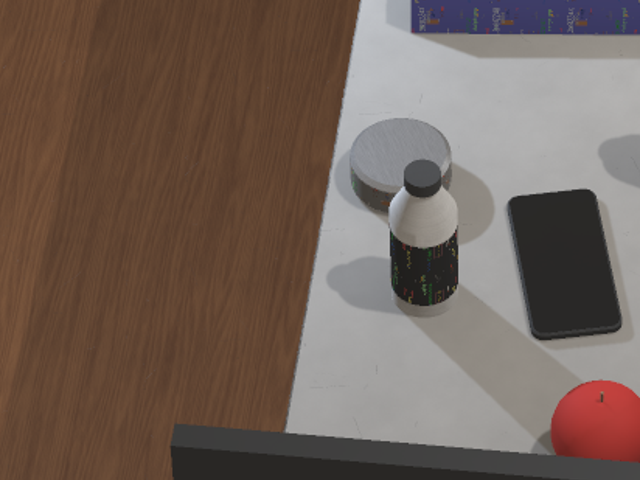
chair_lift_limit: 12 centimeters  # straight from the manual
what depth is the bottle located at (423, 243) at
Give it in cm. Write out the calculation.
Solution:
Actual size ~ 5.5 cm
Edges: (389, 240), (458, 238)
Size in the image = sqrt((458 - 389)**2 + (240 - 238)**2) = 69 px
Focal length ~ 5010 px
Depth = focal length * actual size / size in the image = 5010 * 5.5 / 69 = 399.3 cm
